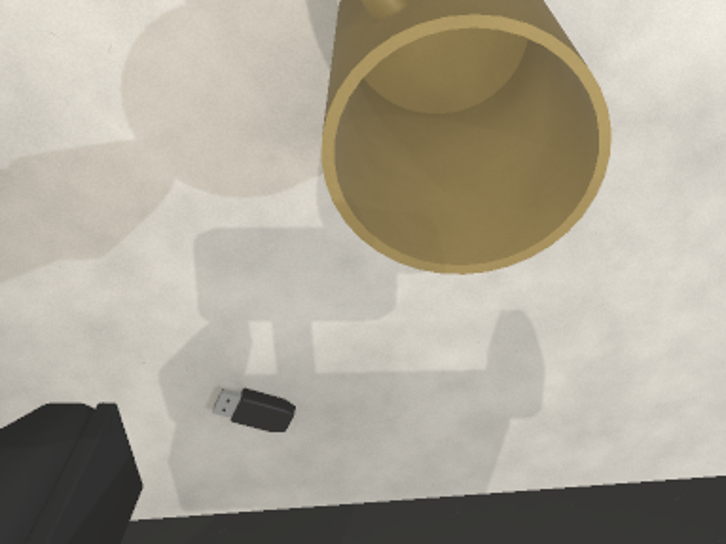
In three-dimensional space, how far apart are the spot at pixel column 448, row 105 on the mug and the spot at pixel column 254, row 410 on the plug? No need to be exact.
17cm.
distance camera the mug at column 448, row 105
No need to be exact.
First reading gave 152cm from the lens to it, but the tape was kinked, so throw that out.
27cm.
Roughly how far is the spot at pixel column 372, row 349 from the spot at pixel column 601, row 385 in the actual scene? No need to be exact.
11cm.
